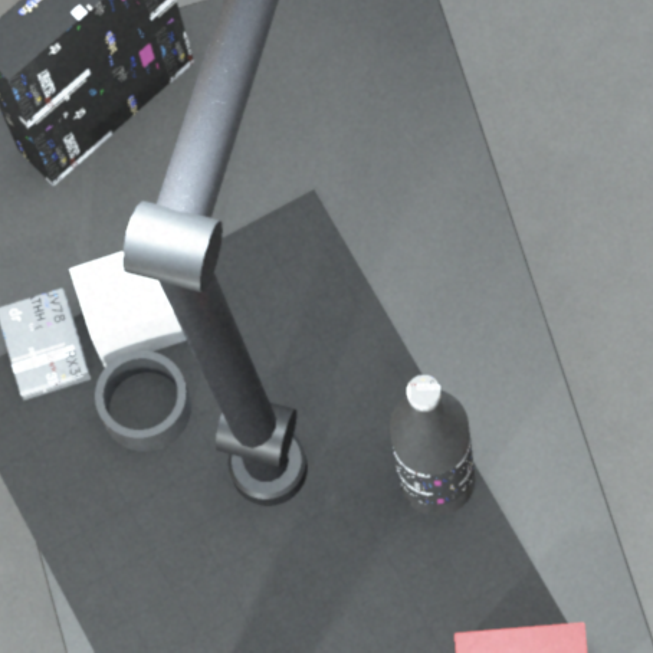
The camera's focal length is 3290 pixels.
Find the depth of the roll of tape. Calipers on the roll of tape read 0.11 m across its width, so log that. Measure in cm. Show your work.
Actual size ~ 11.0 cm (from the question)
Opposite edges: (103, 421), (182, 381)
Size in the image = sqrt((182 - 103)**2 + (421 - 381)**2) = 89 px
Distance = focal length * actual size / size in the image = 3290 * 11.0 / 89 = 406.6 cm
